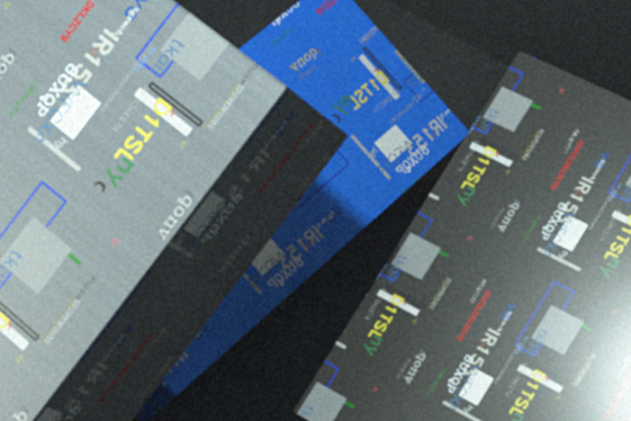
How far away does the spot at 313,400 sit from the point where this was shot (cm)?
90.4
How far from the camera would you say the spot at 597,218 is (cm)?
88.7
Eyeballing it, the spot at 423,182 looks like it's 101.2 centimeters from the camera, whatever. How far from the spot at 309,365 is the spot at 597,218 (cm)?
17.8
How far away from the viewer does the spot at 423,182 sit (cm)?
108.8
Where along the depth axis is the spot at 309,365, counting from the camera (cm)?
102
